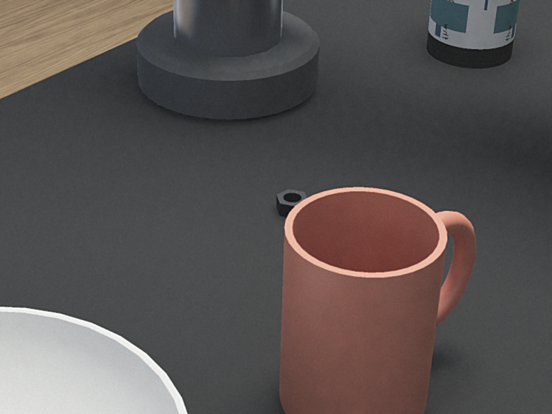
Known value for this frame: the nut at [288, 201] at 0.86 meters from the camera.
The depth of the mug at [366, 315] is 0.59 meters.
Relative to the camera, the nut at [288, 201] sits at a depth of 0.86 meters.
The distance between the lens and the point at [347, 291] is 0.58 meters.
